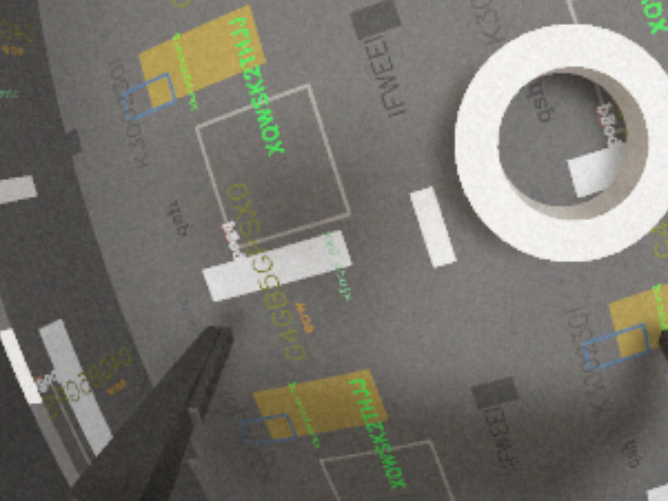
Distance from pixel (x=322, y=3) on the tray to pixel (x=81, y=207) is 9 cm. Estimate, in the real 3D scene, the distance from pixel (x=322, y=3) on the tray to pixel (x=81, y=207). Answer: Based on your figure, 9 cm.
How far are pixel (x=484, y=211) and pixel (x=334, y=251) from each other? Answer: 4 cm
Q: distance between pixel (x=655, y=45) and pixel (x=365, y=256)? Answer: 9 cm
